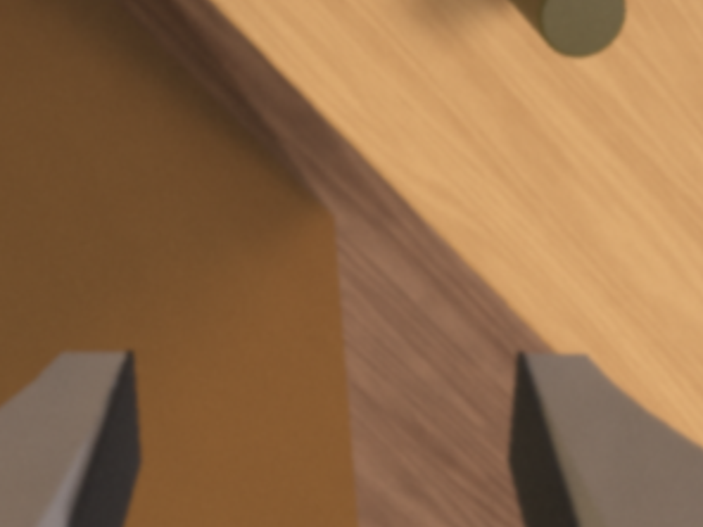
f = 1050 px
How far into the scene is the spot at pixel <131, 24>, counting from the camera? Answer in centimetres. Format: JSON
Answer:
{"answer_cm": 107}
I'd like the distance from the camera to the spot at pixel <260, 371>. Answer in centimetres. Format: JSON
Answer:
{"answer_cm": 77}
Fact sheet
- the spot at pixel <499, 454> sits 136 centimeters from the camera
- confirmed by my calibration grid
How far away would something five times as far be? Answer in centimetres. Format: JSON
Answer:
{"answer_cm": 680}
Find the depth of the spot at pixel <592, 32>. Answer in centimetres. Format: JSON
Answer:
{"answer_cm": 29}
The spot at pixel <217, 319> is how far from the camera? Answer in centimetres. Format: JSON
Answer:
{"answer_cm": 77}
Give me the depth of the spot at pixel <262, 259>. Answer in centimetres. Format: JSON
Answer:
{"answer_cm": 92}
